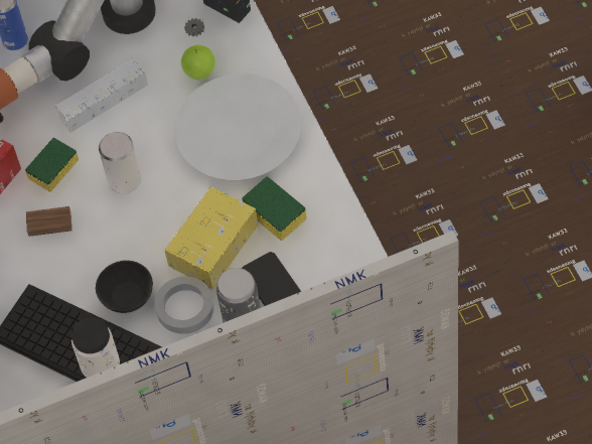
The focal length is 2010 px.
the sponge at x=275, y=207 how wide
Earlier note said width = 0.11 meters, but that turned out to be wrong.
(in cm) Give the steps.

Distance from the camera ≈ 376.2 cm
Edges: (261, 224), (287, 192)
Apparent size = √((287 − 261)² + (224 − 192)²) = 41 px
True size = distance from the camera × apparent size ÷ focal length = 376.2 × 41 ÷ 2010 = 7.7 cm
